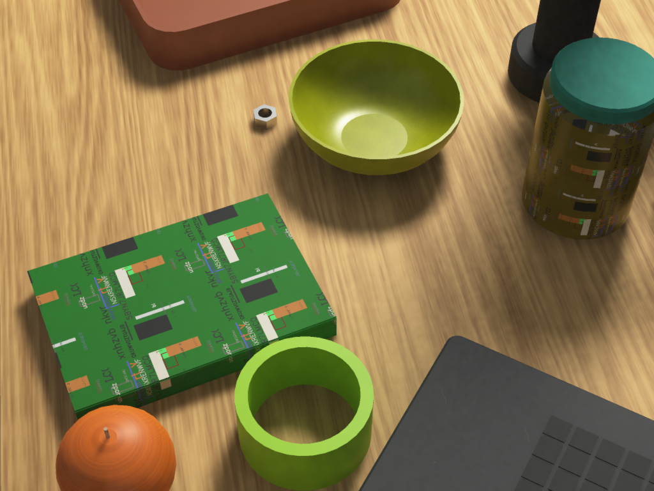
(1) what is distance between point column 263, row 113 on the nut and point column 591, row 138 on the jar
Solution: 0.308 metres
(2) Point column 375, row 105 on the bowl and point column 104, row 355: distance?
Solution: 0.345 metres
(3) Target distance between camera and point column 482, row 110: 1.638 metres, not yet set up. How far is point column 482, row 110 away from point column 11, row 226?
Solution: 0.419 metres
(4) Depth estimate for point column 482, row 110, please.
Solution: 0.982 metres
